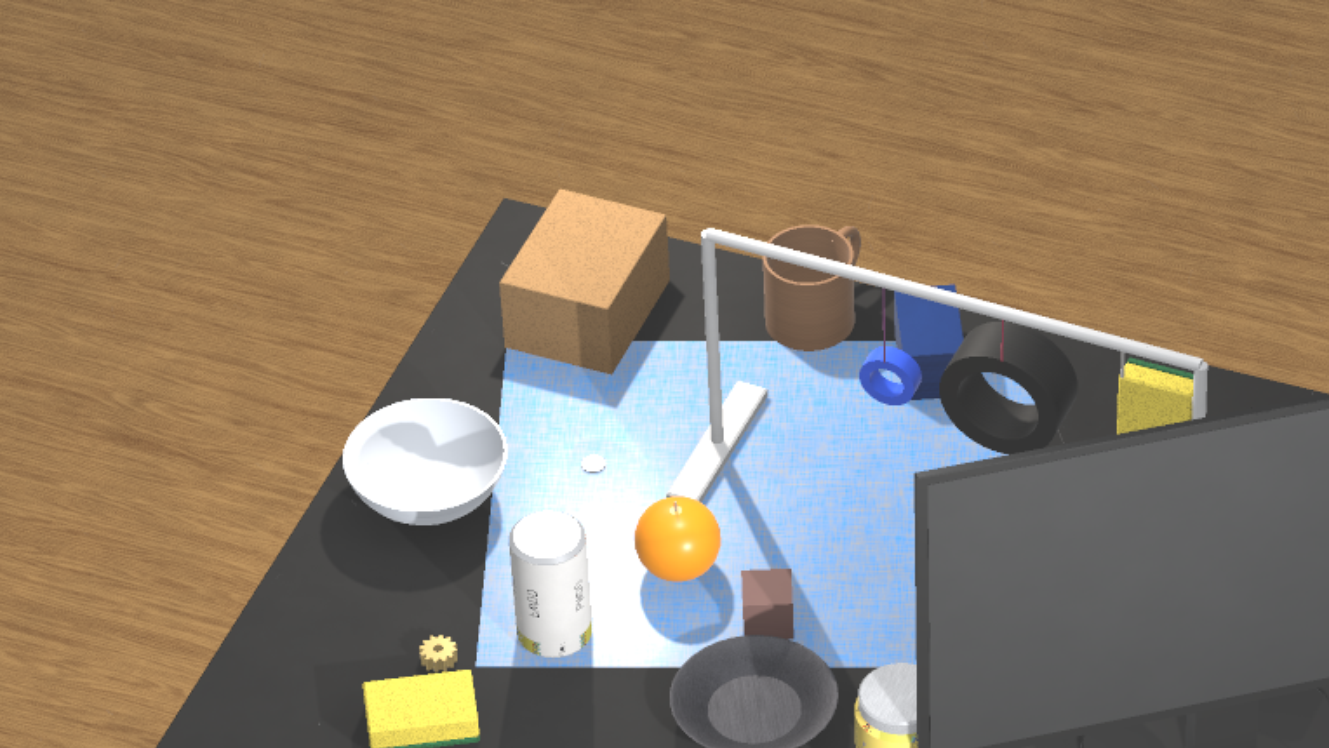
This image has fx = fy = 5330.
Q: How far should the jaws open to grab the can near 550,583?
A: Just about 0.06 m.
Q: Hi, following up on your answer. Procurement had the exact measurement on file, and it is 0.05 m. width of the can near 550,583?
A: 0.05 m, going by the figure you gave.
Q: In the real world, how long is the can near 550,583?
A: 0.1 m.
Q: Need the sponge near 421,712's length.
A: It's 0.07 m long.
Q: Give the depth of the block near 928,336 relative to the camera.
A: 3.77 m from the camera.
